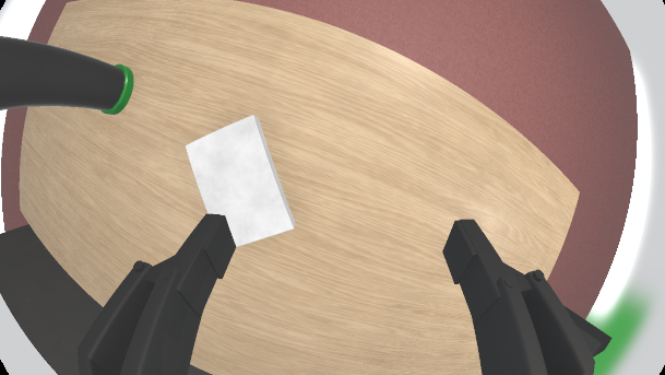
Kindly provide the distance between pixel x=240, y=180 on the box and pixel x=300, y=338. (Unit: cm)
28 centimetres
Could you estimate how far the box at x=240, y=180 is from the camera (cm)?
Estimated at 28 centimetres.
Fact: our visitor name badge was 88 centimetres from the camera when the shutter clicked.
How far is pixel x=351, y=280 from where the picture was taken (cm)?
Depth: 33 centimetres.
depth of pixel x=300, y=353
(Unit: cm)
Around 35 centimetres.
